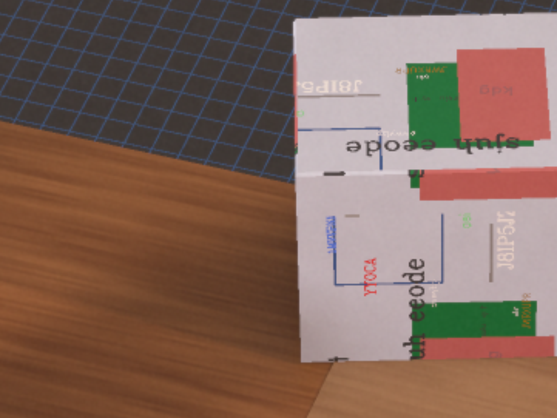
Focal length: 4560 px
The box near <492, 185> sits 1.27 m from the camera.
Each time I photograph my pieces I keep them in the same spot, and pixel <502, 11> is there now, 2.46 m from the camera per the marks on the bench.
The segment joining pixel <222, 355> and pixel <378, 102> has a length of 0.08 m.
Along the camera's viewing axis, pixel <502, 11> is 2.46 m out.
